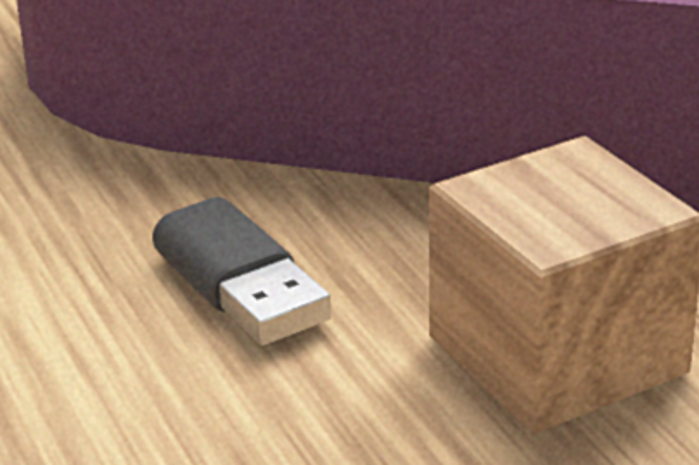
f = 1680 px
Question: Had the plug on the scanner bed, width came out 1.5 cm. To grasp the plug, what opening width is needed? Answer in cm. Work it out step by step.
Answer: Actual size = 1.5 cm, as given
No estimate is needed, so the answer is 1.5 cm.
